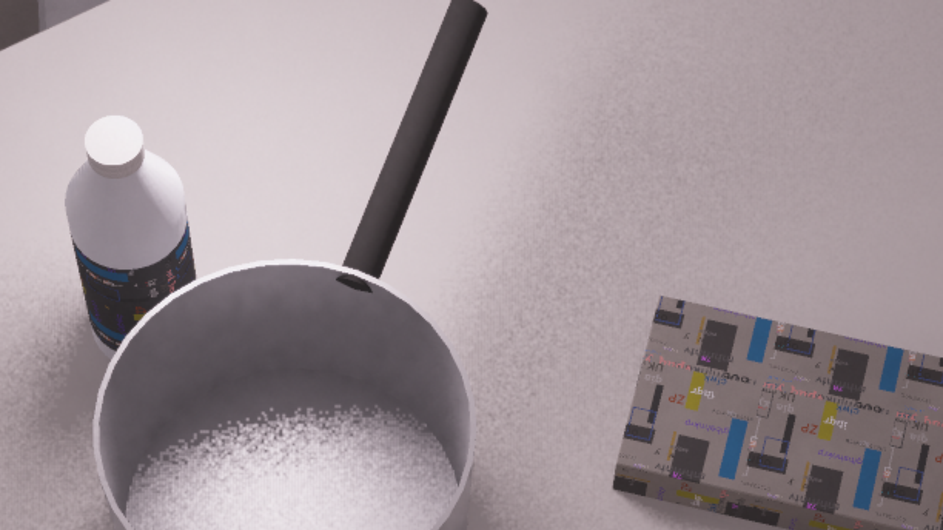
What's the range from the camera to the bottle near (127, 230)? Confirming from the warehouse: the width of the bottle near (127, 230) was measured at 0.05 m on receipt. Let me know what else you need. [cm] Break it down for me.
Actual size = 5.0 cm, as given
Endpoints: (73, 246), (187, 221)
Size in pixels = sqrt((187 - 73)**2 + (246 - 221)**2) = 117 px
Focal length ~ 2780 px
Distance = focal length * actual size / size in pixels = 2780 * 5.0 / 117 = 118.8 cm
